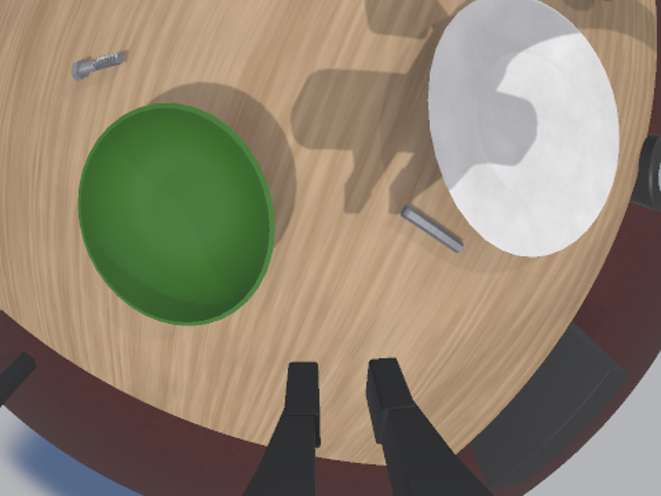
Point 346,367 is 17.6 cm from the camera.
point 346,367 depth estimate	17.6 cm
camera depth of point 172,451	120.2 cm
